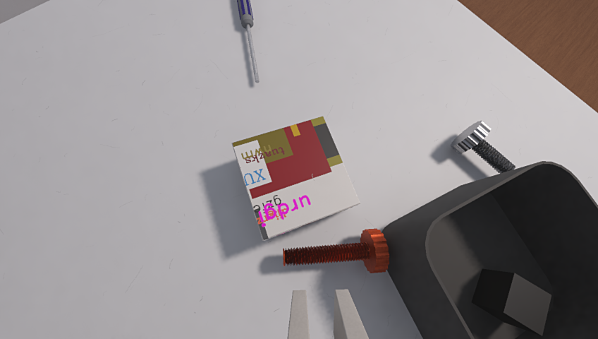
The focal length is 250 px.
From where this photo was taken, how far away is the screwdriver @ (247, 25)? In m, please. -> 0.293 metres
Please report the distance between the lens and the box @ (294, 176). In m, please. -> 0.213 metres
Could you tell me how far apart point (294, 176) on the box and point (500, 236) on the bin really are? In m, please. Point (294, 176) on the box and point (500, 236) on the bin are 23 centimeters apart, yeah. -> 0.23 metres
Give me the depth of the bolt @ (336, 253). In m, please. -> 0.217 metres
